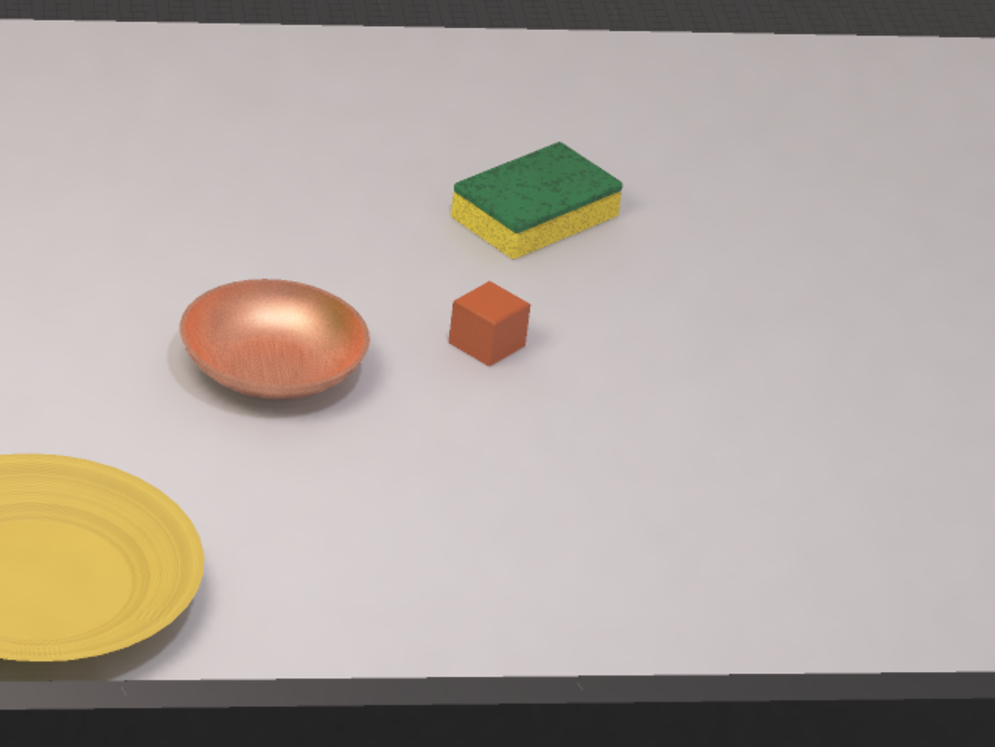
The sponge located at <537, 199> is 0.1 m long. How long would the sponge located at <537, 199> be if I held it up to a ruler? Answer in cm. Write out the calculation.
True span ~ 10.0 cm (as stated)
No estimate is needed, so the answer is 10.0 cm.
